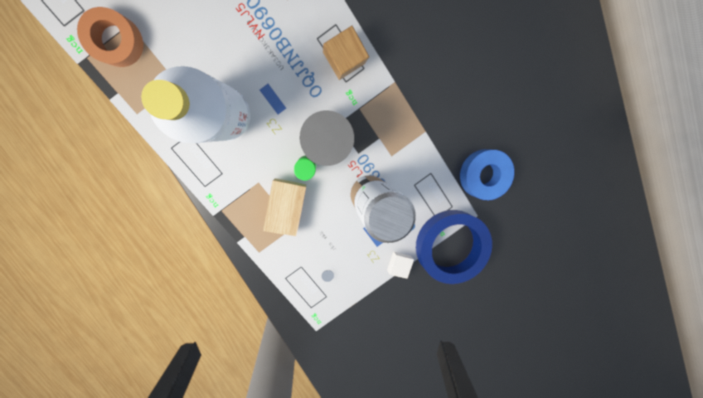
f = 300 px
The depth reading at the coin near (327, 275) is 44 centimeters.
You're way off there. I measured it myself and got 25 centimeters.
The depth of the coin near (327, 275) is 25 centimeters.
